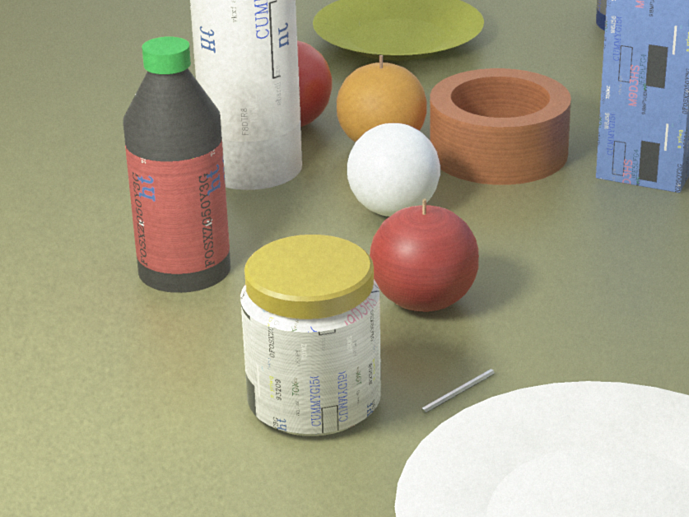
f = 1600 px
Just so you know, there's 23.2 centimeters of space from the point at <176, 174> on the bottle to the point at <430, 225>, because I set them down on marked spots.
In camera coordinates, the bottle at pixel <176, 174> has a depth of 144 centimeters.
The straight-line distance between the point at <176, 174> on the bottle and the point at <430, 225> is 23.2 centimeters.
